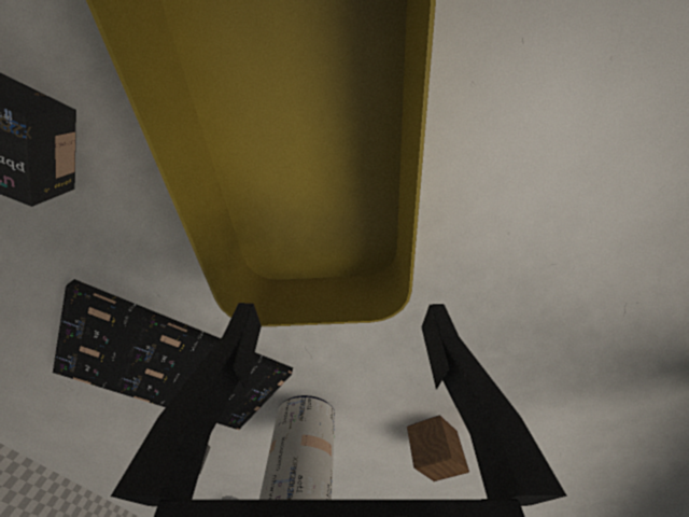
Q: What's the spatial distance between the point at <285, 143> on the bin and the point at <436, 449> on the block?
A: Around 380 millimetres
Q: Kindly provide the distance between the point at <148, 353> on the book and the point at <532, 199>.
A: Around 384 millimetres
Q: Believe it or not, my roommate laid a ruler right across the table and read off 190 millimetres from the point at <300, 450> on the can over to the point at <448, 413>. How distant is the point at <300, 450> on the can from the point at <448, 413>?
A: 190 millimetres
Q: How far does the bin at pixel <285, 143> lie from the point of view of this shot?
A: Around 176 millimetres
